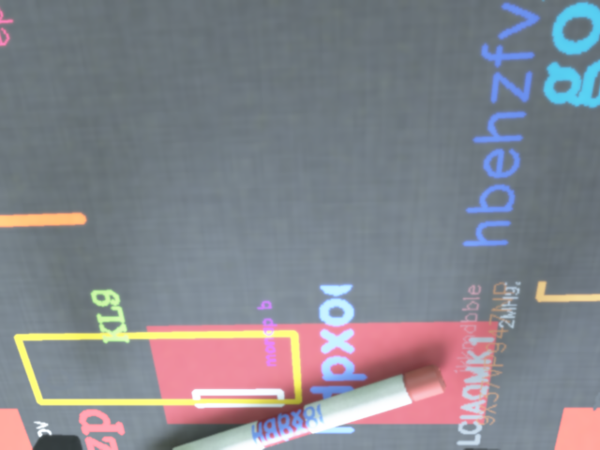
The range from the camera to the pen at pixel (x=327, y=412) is 13 cm.
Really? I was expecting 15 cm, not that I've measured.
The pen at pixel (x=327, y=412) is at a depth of 13 cm.
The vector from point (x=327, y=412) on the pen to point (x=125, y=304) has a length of 6 cm.
